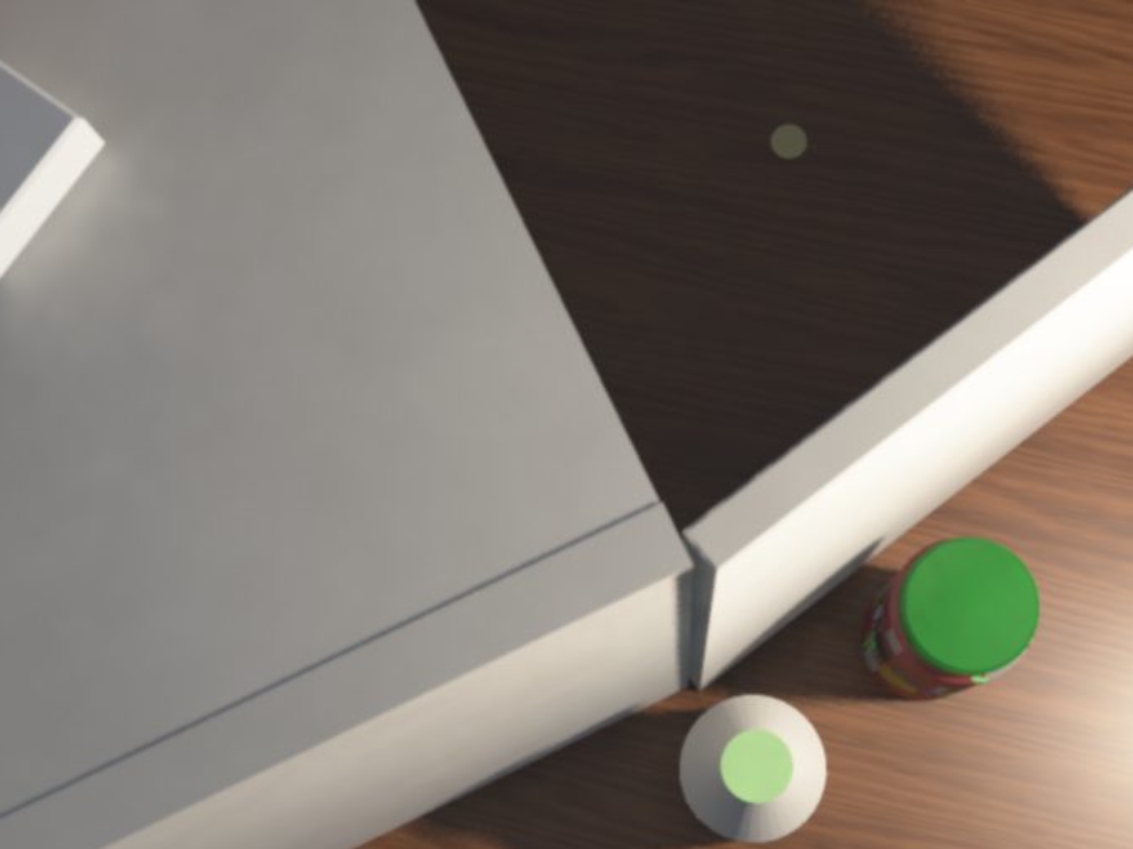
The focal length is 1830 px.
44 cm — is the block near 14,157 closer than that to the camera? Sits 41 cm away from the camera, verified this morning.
Yes.
